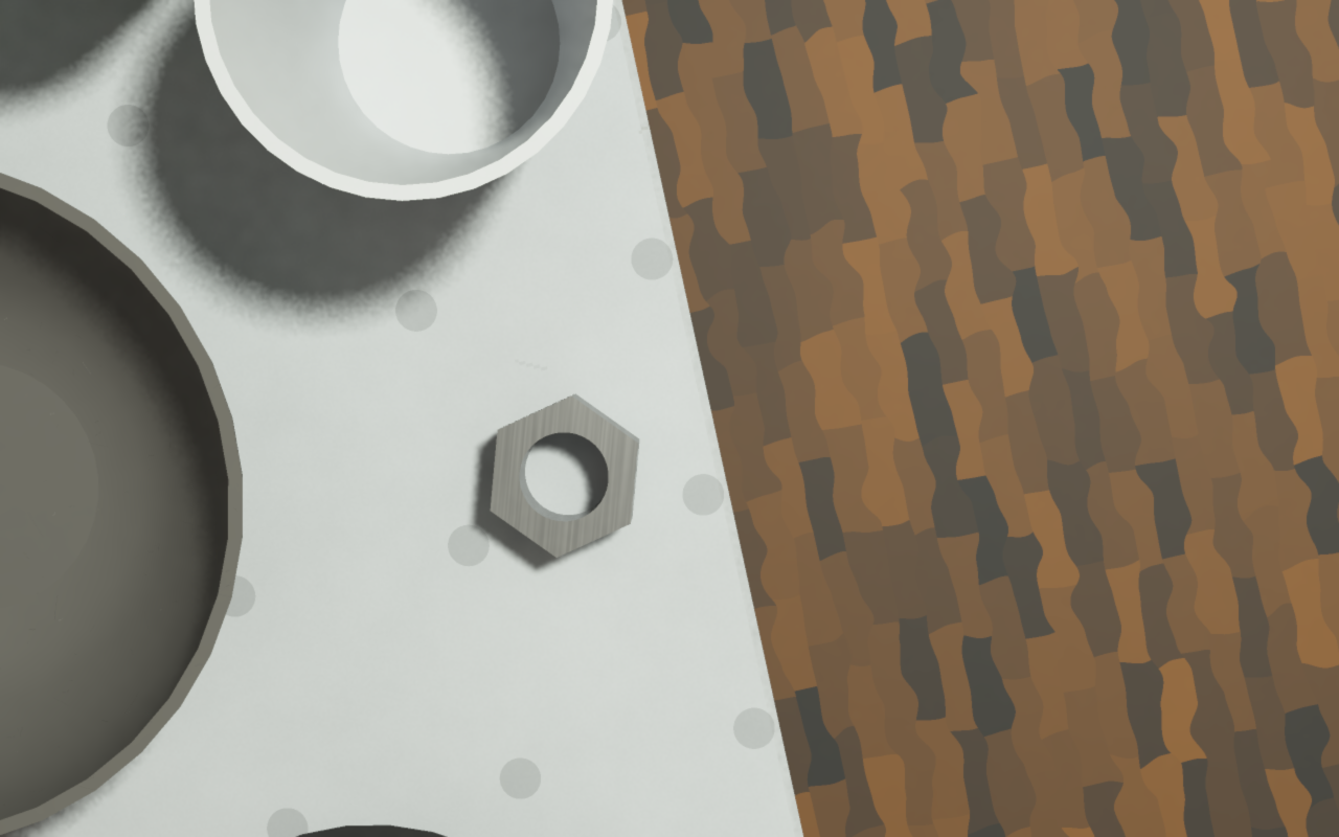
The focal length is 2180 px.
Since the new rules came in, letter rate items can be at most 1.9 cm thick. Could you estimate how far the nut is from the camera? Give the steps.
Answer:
True span ≈ 3.7 cm
Endpoints: (490, 510), (639, 442)
Span in the image = √((639 - 490)² + (510 - 442)²) = 164 px
Depth = focal length · true span / span in the image = 2180 · 3.7 / 164 = 49.2 cm
